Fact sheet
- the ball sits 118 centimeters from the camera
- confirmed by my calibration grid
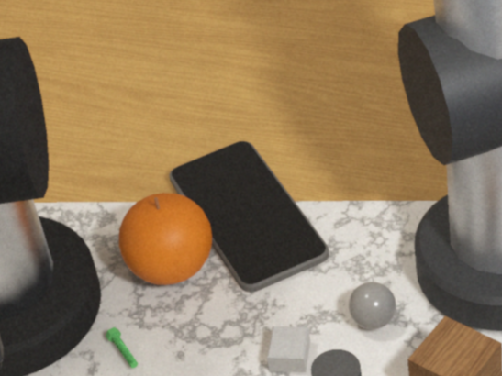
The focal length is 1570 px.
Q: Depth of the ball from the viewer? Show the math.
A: Distance from the camera = 118.0 cm (given)
No estimate is needed, so the answer is 118.0 cm.
